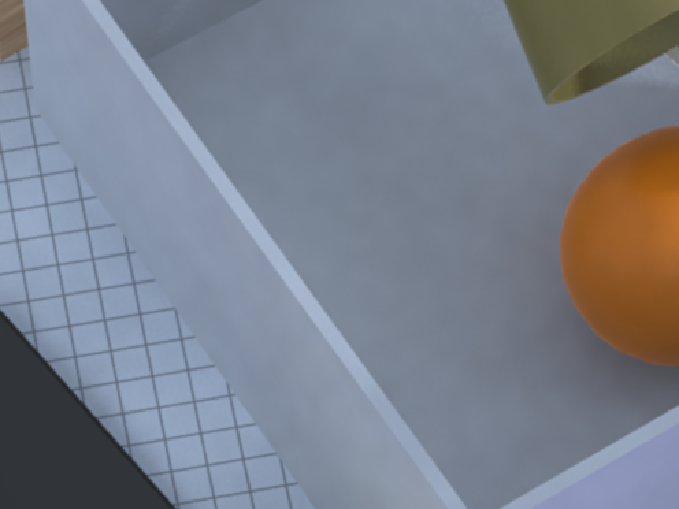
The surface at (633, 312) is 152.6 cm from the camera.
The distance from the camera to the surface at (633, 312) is 152.6 cm.
